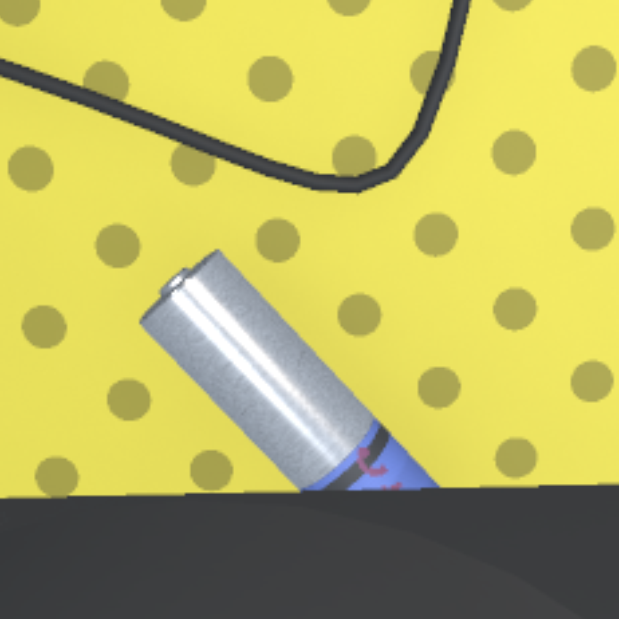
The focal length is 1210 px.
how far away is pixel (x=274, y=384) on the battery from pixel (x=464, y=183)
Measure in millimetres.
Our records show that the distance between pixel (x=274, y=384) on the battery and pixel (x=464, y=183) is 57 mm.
57 mm.
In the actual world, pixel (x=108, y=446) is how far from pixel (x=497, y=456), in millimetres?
82 mm.
